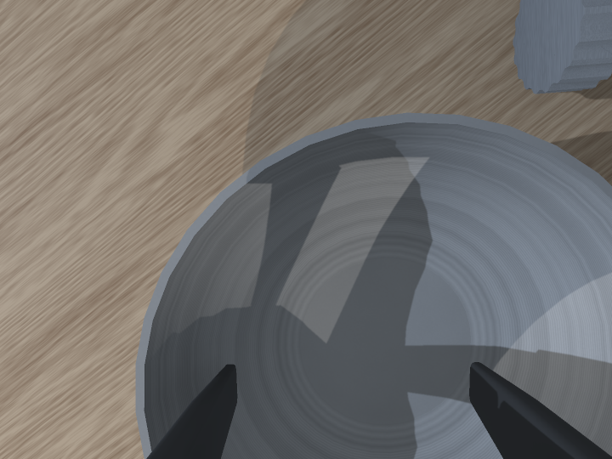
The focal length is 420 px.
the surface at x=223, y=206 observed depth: 5 in
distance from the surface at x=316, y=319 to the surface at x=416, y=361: 2 in
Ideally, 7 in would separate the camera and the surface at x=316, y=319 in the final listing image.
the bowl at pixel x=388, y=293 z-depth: 8 in
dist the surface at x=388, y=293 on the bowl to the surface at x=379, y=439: 3 in
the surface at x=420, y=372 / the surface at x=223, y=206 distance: 5 in
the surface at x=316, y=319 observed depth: 8 in
